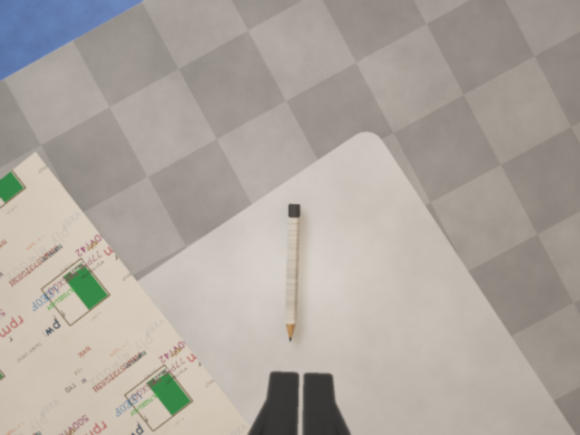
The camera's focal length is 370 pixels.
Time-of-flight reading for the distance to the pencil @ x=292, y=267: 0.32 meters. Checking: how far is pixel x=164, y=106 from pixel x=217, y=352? 0.222 meters
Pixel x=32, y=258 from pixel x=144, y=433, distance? 0.185 meters
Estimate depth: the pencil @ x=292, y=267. 0.32 meters
